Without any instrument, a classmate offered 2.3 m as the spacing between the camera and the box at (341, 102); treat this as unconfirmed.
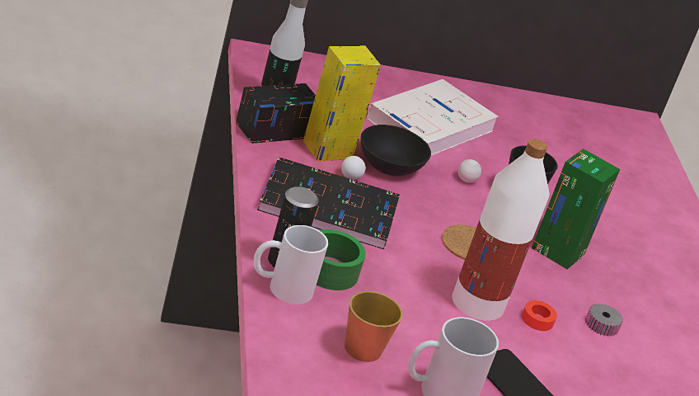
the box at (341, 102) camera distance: 2.58 m
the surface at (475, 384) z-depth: 2.15 m
